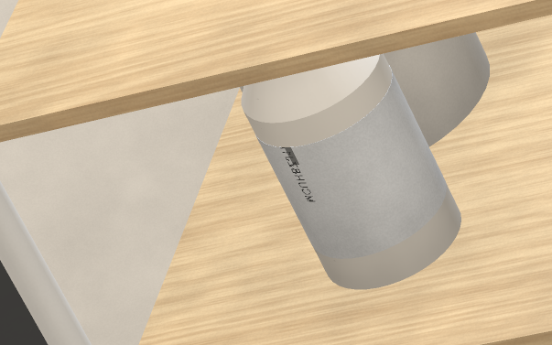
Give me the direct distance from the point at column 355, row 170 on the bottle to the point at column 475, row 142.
around 0.1 metres
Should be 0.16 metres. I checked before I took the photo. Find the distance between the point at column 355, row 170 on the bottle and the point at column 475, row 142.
0.16 metres
